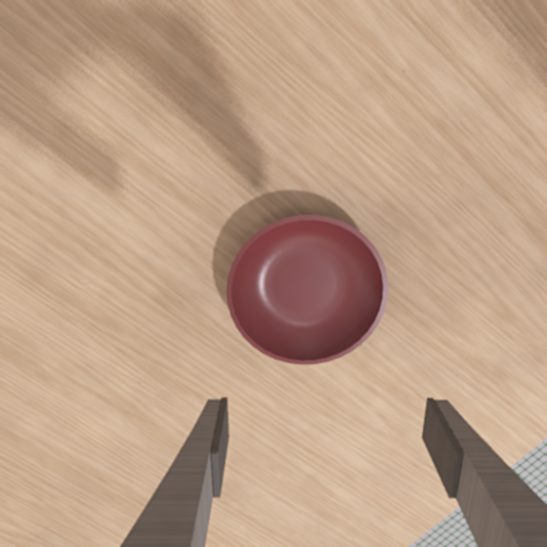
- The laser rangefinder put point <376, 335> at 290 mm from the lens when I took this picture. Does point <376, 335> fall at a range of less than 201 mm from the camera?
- No.
